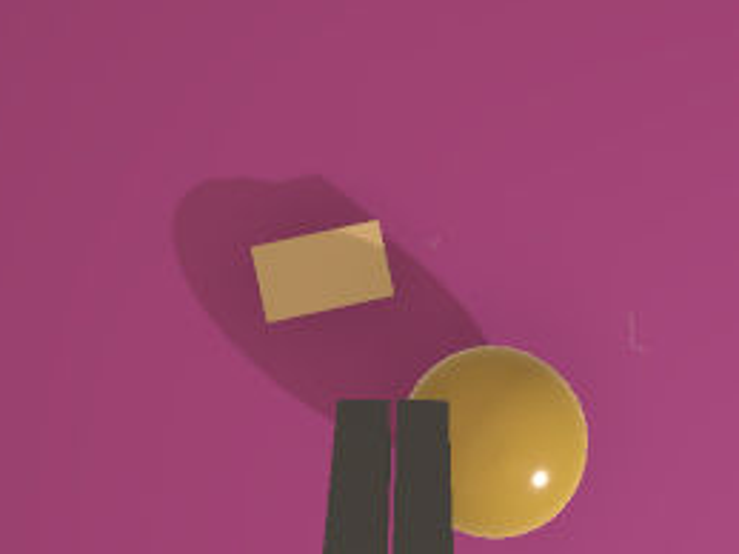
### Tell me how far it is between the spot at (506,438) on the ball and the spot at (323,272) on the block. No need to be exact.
Approximately 8 cm

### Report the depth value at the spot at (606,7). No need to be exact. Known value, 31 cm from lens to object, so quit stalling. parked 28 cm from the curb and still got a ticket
31 cm

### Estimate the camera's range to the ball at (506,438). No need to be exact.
Approximately 26 cm

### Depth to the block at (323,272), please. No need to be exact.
Approximately 30 cm

